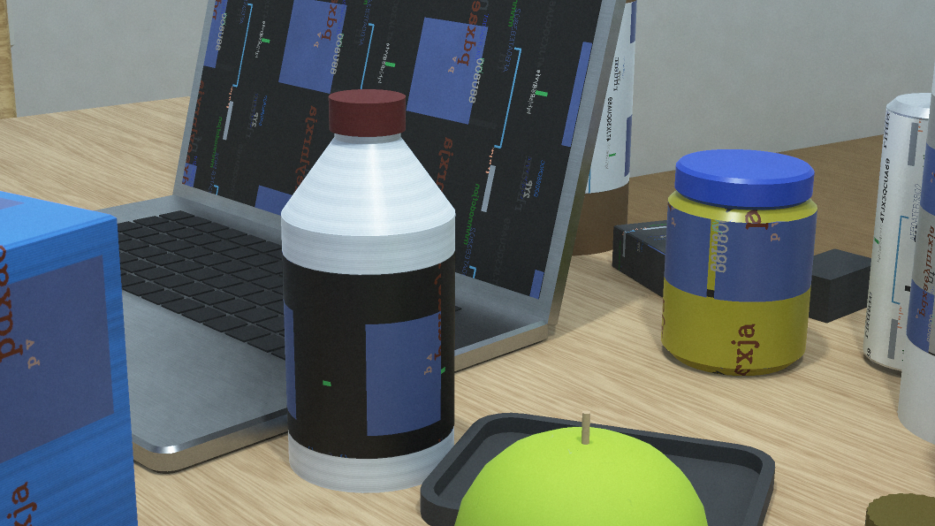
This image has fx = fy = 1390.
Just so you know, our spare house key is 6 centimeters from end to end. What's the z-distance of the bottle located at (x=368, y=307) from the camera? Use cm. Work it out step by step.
Actual size ≈ 16.0 cm
Edge pixels: (368, 89), (368, 492)
Size in pixels = 492 - 89 = 403 px
Depth = focal length × actual size / size in pixels = 1390 × 16.0 / 403 = 55.2 cm
